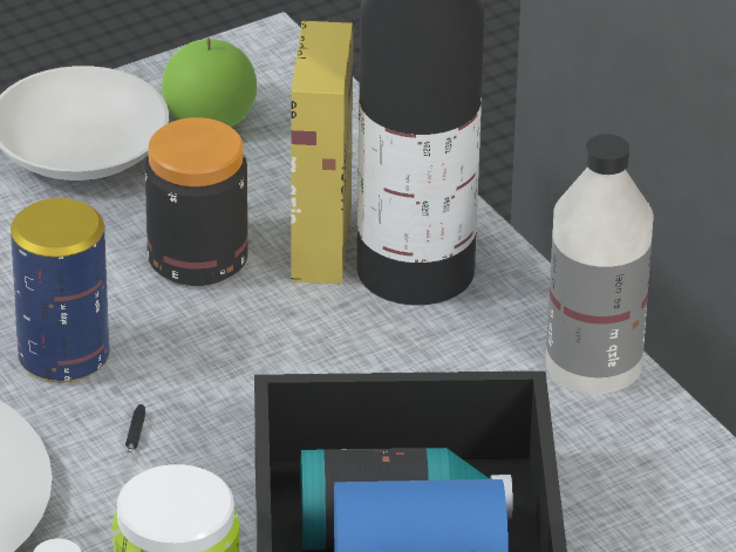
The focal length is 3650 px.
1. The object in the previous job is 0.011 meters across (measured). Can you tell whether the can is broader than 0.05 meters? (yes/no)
Yes
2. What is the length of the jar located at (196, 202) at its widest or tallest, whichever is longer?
0.12 meters
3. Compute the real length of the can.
0.13 meters
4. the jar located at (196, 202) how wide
0.07 meters
